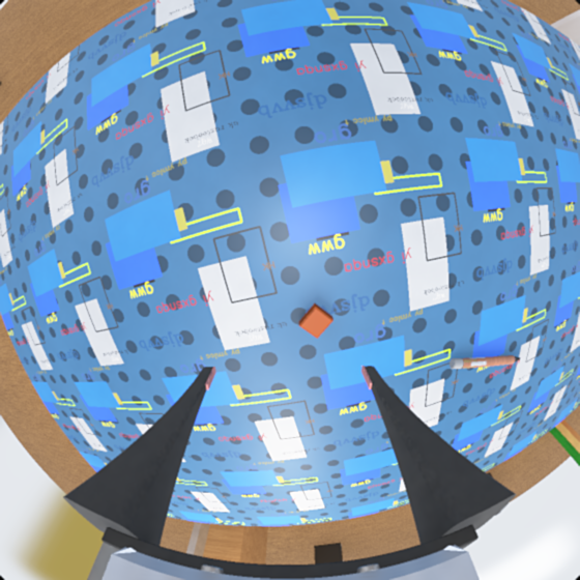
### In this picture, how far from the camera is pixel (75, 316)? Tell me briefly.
Looks like 0.213 m.

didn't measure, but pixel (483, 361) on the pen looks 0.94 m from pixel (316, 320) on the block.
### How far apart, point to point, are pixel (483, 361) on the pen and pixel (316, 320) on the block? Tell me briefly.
Close to 0.196 m.

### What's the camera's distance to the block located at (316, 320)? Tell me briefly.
Close to 0.196 m.

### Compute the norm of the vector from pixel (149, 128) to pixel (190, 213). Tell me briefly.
Close to 0.09 m.

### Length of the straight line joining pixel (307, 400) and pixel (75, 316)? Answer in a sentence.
I get 0.273 m.

